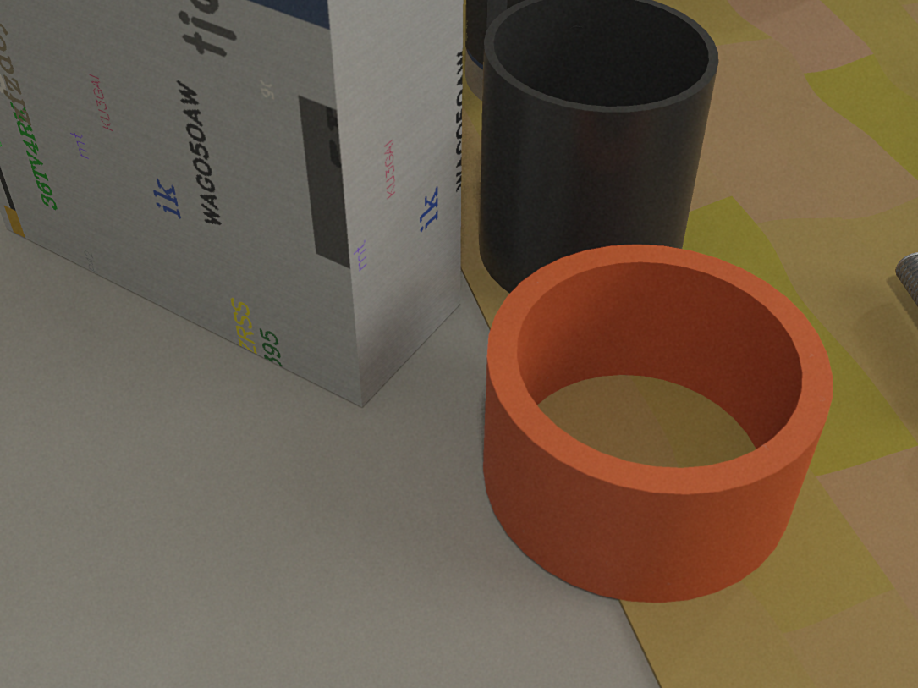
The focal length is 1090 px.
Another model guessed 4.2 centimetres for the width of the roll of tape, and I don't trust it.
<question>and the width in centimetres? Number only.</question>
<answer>8.7</answer>
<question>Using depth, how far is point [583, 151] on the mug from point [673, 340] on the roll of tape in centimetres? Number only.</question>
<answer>6.5</answer>
